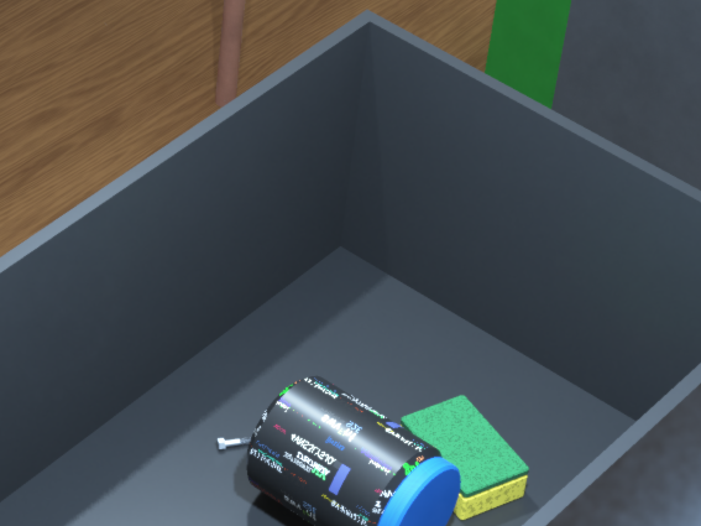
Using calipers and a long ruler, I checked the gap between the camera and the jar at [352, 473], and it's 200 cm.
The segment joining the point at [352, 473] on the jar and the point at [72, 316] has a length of 22 cm.
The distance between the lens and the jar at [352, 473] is 200 cm.
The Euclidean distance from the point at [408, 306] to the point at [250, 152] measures 22 cm.
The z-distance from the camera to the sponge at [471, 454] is 210 cm.
